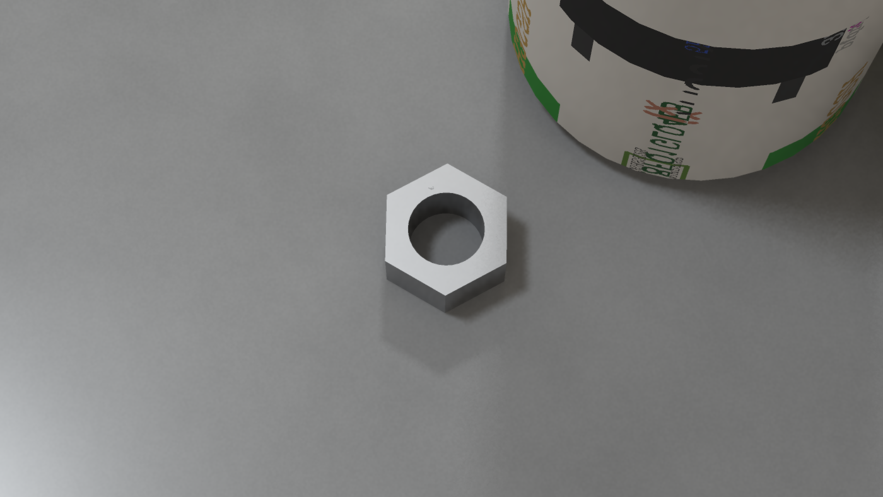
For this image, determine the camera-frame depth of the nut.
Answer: Approximately 39.8 centimetres.
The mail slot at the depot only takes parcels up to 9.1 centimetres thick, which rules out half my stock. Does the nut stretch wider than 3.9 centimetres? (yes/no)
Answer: No.
